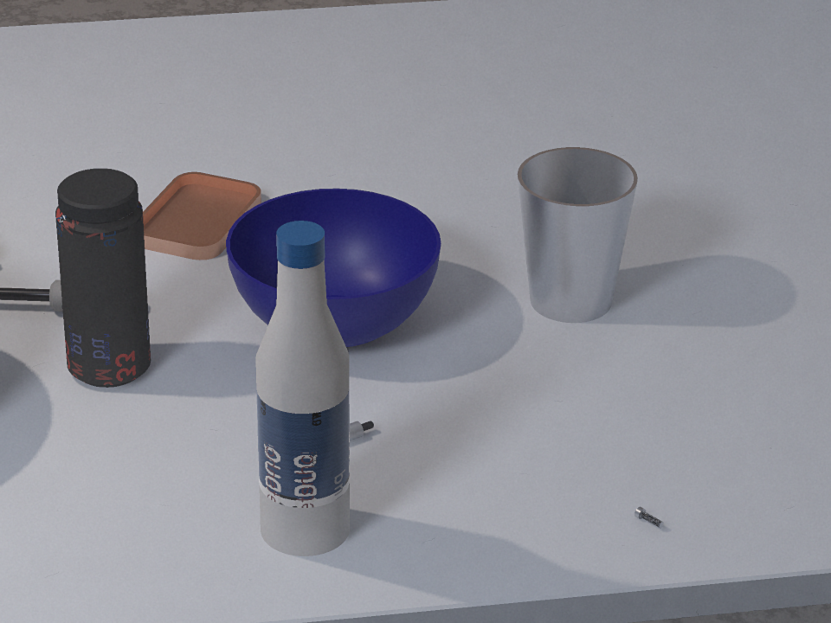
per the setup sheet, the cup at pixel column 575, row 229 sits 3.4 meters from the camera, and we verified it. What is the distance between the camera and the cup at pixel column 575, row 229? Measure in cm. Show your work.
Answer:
Distance: about 340.0 cm, as given
No estimate is needed, so the answer is 340.0 cm.
